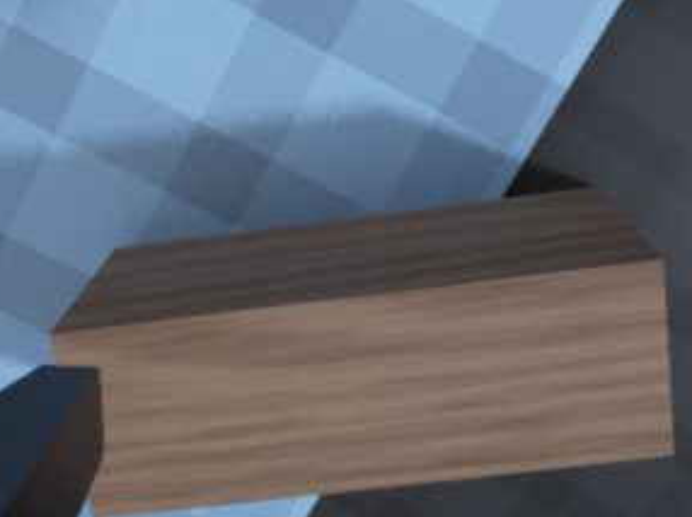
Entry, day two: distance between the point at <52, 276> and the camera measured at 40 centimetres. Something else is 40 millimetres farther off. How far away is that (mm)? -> 440 millimetres
